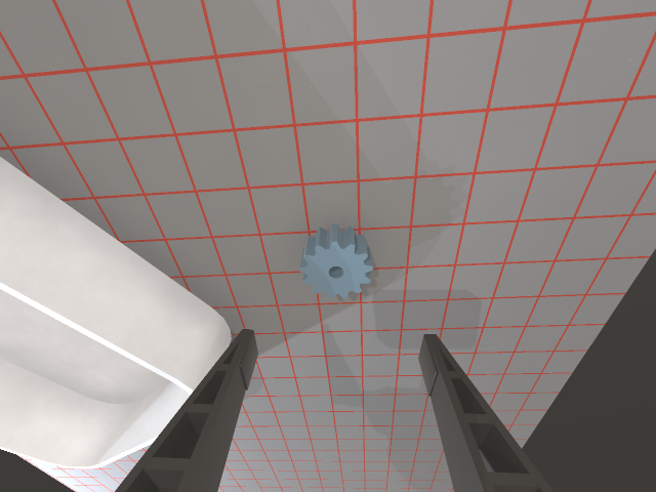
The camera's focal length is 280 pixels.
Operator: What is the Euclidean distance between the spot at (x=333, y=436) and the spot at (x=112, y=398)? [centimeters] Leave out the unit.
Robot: 26.7
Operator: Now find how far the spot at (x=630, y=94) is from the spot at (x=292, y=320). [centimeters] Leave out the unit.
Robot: 25.6
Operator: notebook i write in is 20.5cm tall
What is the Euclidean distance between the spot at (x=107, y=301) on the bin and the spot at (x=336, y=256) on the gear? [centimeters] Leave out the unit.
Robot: 14.8
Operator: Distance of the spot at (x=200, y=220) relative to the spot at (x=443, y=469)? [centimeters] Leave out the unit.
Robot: 48.1
